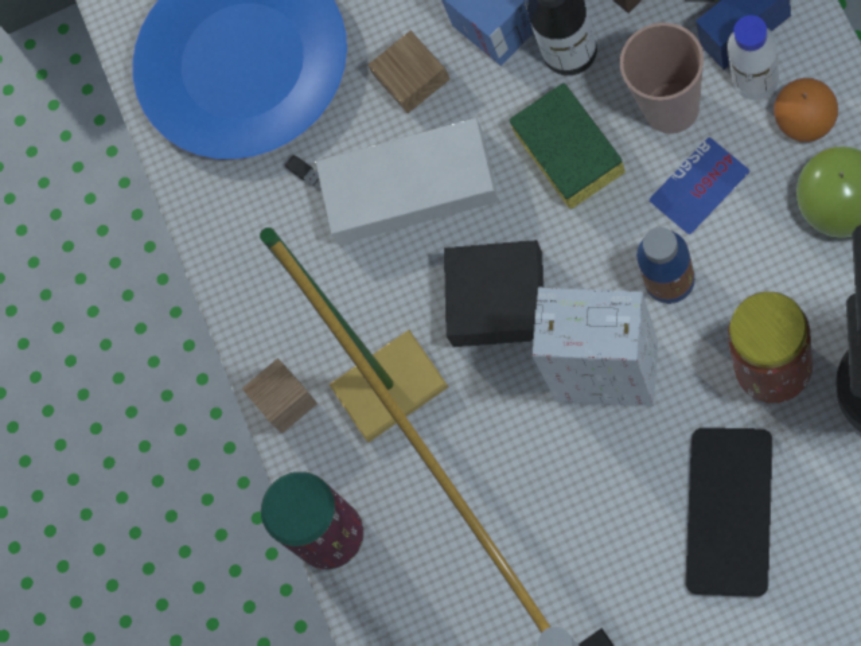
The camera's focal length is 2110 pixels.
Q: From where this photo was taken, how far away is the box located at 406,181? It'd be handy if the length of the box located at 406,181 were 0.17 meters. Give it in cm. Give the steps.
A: Physical size ~ 16.3 cm
Endpoints: (324, 203), (489, 159)
Apparent size = sqrt((489 - 324)**2 + (203 - 159)**2) = 171 px
Distance = focal length * physical size / apparent size = 2110 * 16.3 / 171 = 201.1 cm
